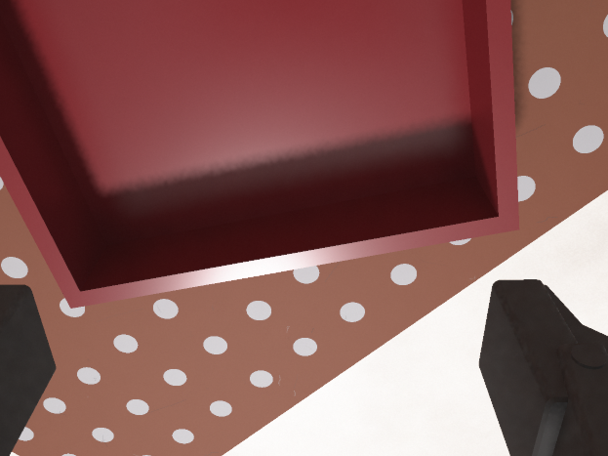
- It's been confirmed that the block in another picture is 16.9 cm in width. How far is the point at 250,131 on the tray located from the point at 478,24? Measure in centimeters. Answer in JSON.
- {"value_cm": 8.8}
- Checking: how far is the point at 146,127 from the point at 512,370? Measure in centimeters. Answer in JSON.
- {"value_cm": 16.7}
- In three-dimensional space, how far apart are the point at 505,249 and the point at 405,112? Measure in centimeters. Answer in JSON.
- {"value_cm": 7.8}
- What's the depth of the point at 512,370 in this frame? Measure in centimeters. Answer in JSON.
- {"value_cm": 9}
